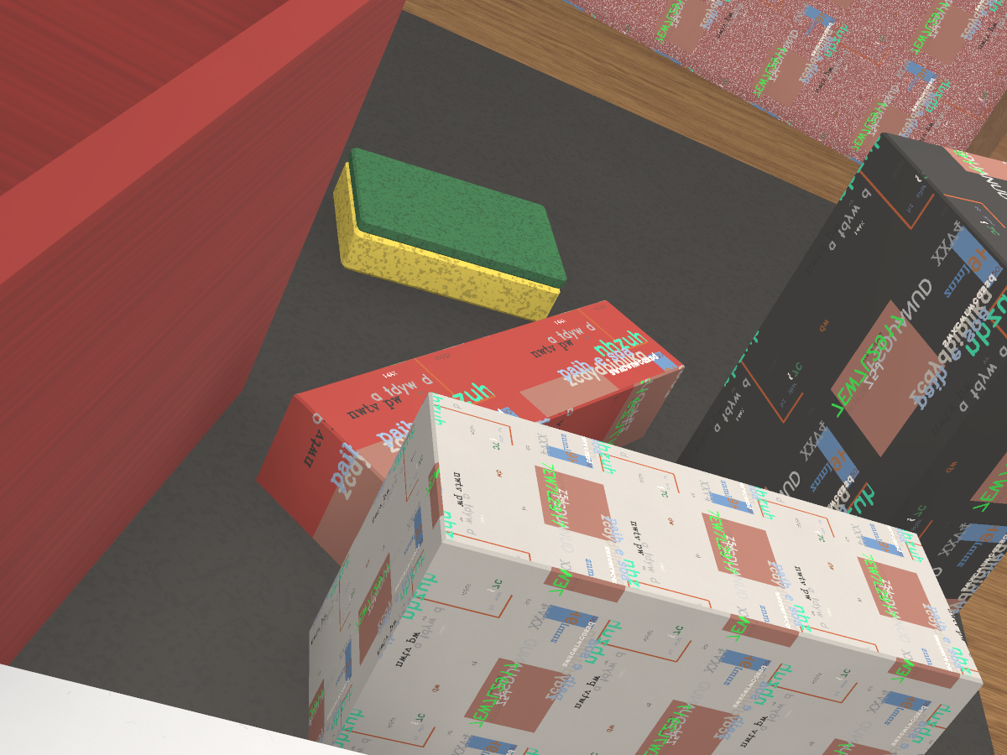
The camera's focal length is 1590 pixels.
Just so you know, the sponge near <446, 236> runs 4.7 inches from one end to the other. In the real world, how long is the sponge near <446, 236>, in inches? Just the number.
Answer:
4.7
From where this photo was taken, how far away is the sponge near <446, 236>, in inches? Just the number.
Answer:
30
